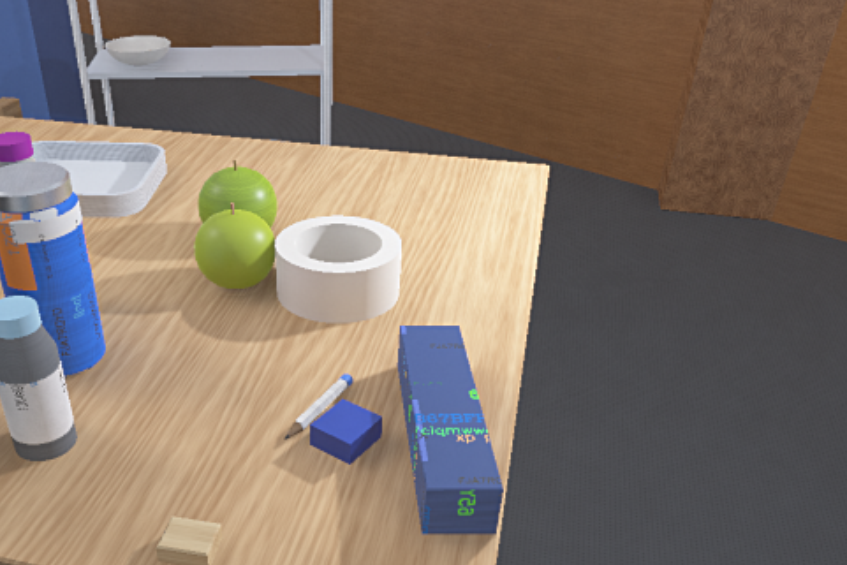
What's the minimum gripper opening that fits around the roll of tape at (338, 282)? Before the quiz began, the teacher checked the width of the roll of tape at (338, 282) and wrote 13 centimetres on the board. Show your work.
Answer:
Physical span = 13.0 cm (from the question)
No estimate is needed, so the answer is 13.0 cm.
